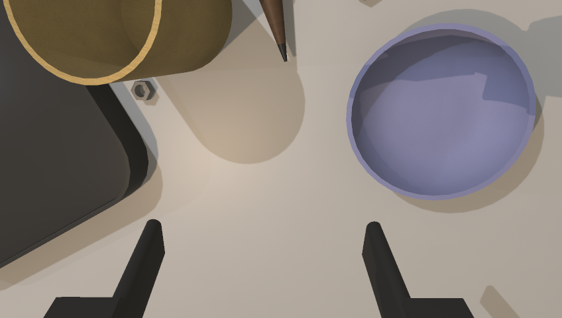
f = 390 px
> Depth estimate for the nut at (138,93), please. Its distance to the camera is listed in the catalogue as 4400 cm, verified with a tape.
That 4400 cm doesn't fit this picture. I'd estimate 27.4 cm.
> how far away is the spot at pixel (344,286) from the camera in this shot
28.6 cm
